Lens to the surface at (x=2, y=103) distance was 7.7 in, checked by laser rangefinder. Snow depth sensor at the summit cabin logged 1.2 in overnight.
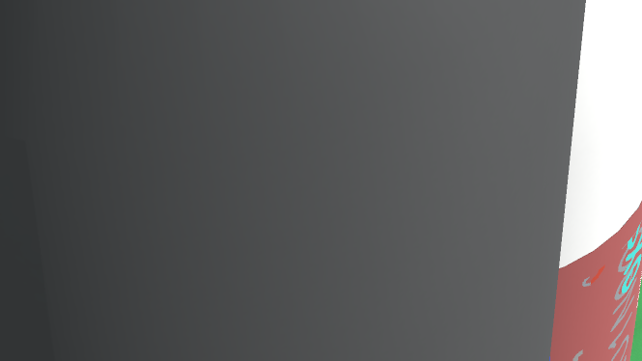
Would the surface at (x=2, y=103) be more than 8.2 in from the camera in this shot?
no
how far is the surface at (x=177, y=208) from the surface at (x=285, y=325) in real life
0.7 in
